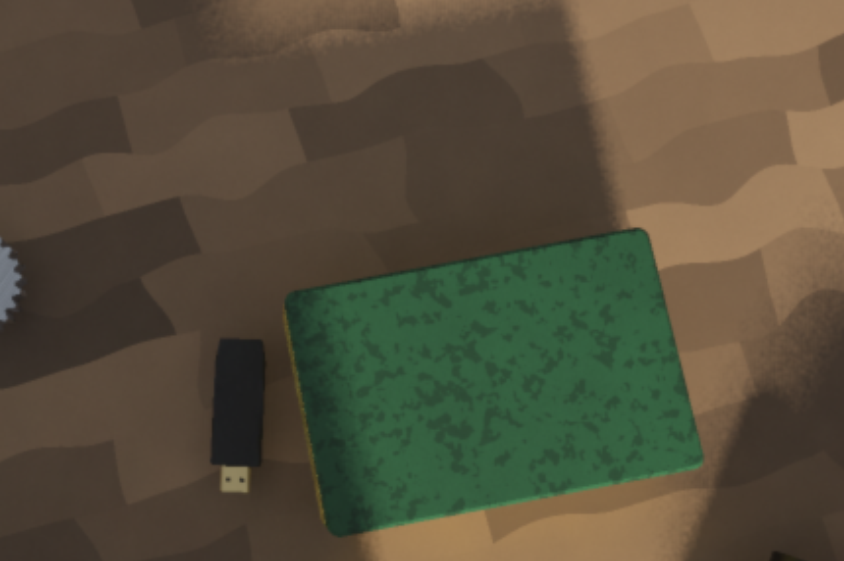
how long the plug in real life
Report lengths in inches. 1.6 inches.
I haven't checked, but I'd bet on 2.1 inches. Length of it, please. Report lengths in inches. 1.6 inches.
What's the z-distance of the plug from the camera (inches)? 13.1 inches.
